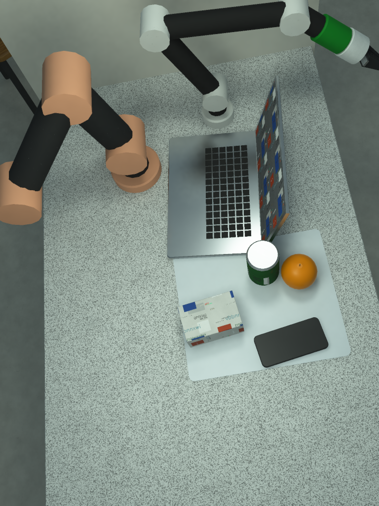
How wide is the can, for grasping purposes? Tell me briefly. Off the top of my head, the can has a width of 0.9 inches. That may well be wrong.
2.8 inches wide.
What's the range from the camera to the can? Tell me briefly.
Maybe 46.5 inches.
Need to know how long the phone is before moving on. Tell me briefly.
close to 6.1 inches
